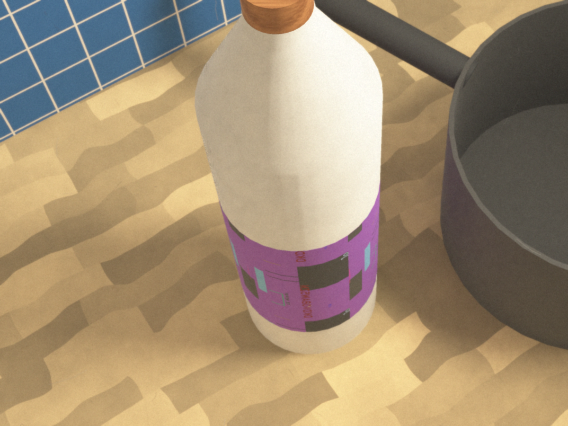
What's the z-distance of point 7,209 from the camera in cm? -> It's roughly 70.3 cm from the lens.
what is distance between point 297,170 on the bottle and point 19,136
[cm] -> Around 37 cm, point to point.
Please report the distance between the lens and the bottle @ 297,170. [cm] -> Approximately 42.9 cm.
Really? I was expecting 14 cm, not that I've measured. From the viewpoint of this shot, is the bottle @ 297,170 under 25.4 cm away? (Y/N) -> N
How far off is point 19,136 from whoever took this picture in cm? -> Its depth is about 73.3 cm.
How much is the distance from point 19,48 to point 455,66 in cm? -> Around 29.9 cm.
